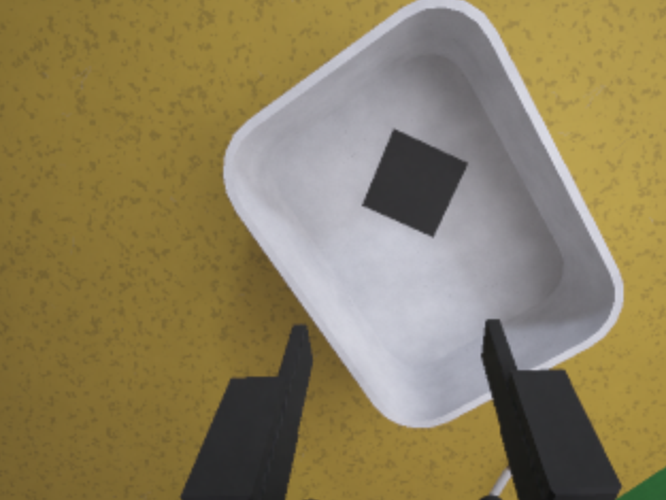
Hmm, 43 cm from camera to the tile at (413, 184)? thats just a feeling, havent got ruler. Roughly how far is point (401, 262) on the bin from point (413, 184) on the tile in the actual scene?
6.3 cm
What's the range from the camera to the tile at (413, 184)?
32.2 cm
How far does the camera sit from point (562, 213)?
25.6 cm
